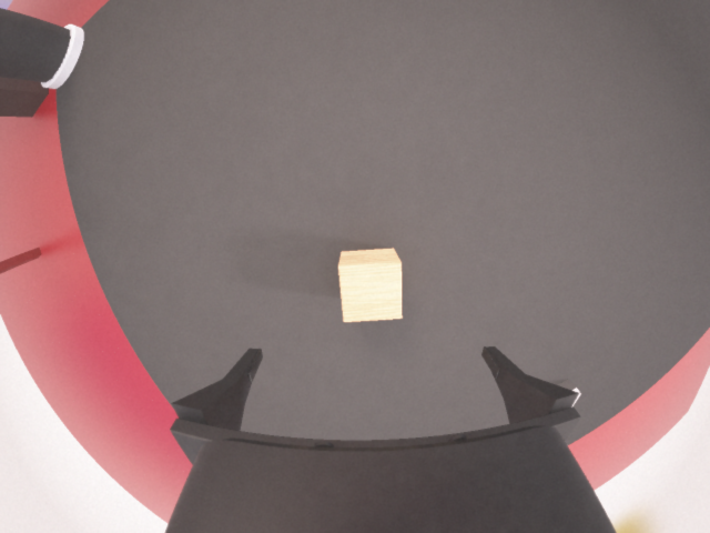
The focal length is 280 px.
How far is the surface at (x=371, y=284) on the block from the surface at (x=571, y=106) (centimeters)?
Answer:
26
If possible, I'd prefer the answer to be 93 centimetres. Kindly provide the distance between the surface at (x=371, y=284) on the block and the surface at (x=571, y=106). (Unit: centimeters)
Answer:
26
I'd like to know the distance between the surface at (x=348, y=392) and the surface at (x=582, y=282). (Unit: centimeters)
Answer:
28
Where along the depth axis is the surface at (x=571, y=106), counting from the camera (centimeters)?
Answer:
18
